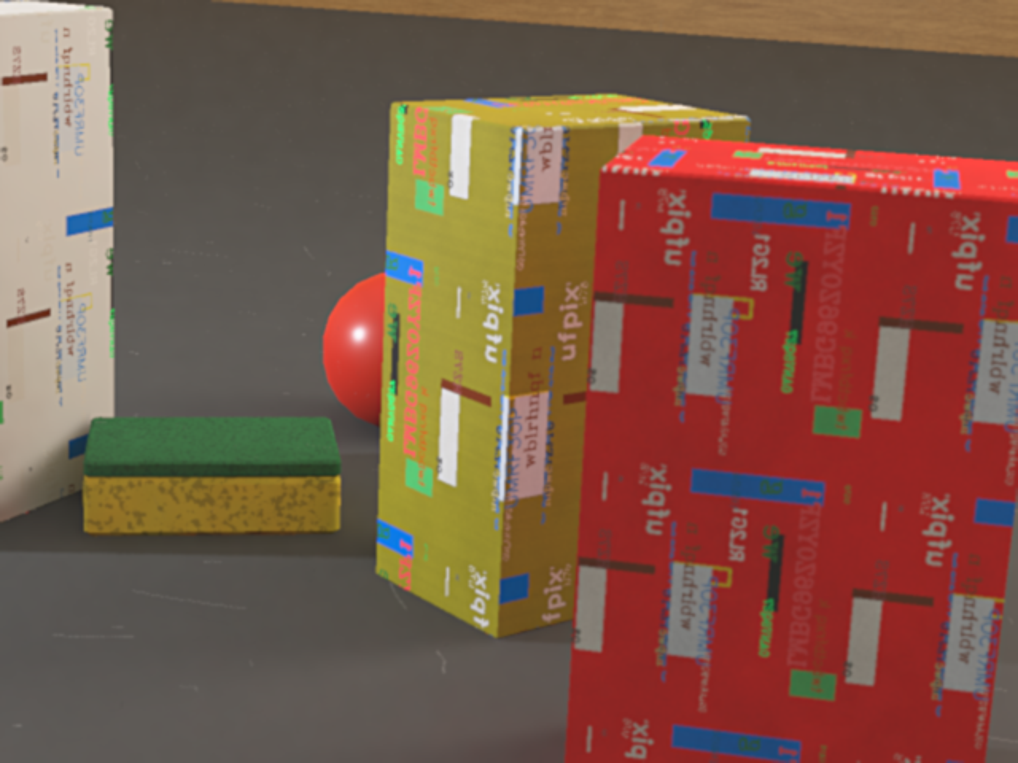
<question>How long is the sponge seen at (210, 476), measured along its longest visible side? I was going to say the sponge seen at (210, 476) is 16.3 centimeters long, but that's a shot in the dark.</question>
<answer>8.5 centimeters</answer>
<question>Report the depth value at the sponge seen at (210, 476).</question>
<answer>65.4 centimeters</answer>
